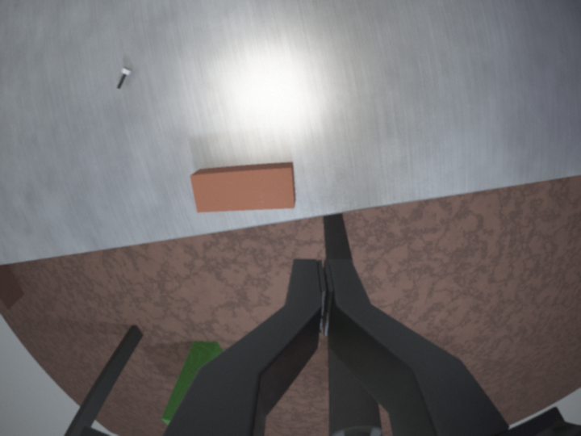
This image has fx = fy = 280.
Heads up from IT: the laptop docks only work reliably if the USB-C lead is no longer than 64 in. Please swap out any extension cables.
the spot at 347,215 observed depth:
47.6 in
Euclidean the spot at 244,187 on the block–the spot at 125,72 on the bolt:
5.6 in
